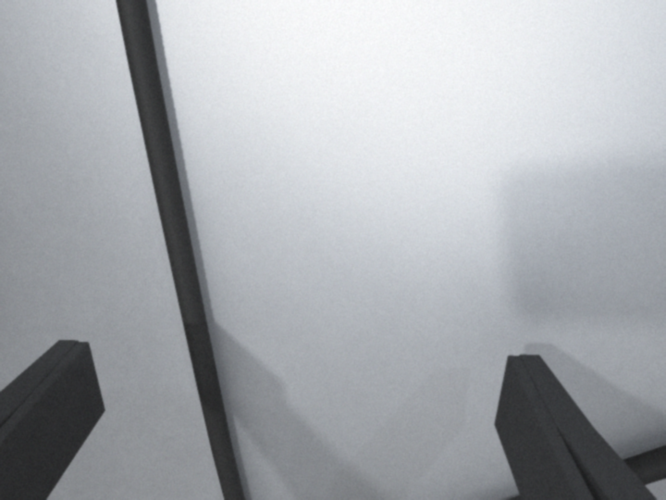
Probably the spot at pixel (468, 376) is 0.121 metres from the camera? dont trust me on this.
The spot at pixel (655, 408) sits 0.107 metres from the camera.
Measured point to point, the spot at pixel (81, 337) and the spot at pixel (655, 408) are 0.156 metres apart.
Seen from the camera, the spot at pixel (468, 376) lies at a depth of 0.117 metres.
